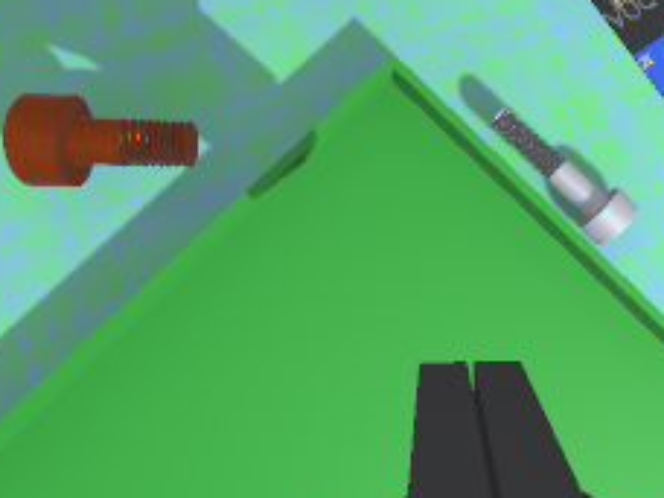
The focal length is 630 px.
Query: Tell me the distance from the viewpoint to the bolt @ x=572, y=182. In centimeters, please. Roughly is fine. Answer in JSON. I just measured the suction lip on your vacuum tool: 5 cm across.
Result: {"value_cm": 16}
